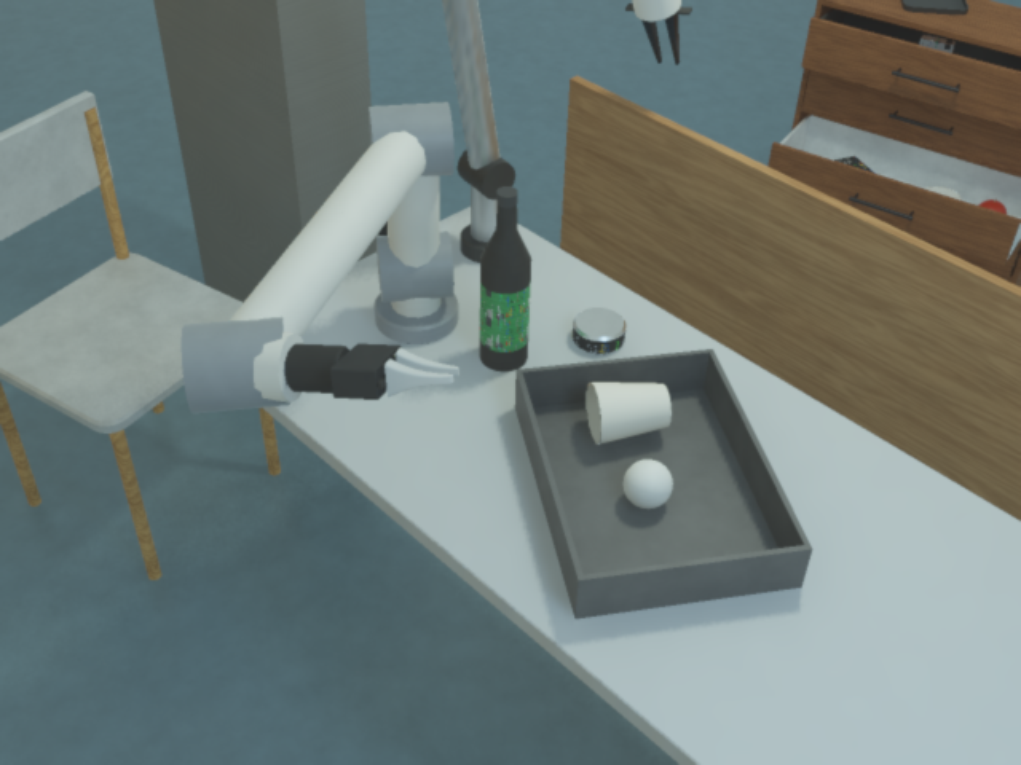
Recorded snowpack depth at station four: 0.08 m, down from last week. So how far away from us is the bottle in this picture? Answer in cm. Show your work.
True size ≈ 7.3 cm
Edge pixels: (480, 278), (530, 278)
Size in pixels = 530 - 480 = 50 px
Focal length ≈ 1190 px
Distance from the camera = focal length · true size / size in pixels = 1190 · 7.3 / 50 = 173.7 cm
